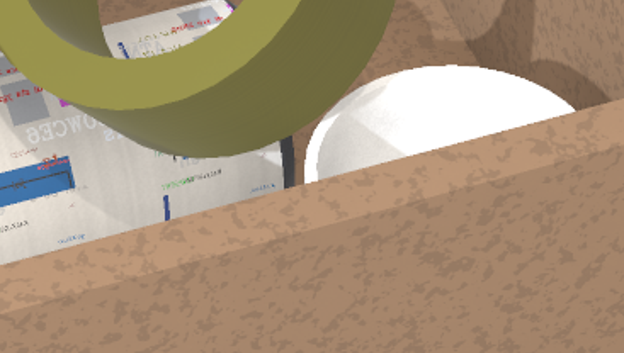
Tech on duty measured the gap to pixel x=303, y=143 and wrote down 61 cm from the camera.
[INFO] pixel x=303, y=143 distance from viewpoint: 61 cm.
